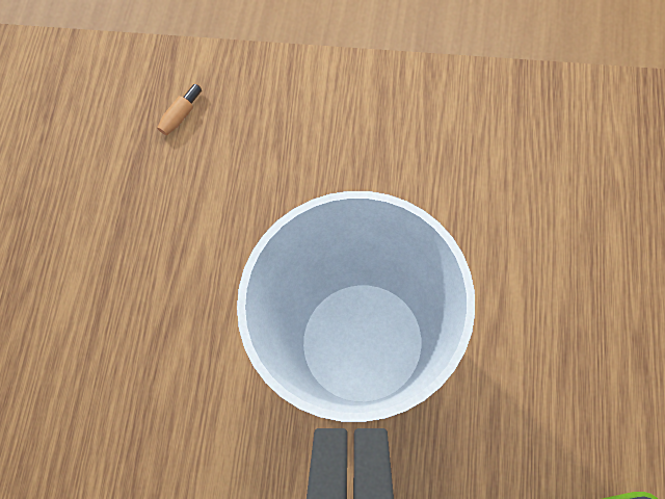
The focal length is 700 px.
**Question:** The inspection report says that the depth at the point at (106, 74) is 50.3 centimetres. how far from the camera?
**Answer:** 50.3 centimetres.

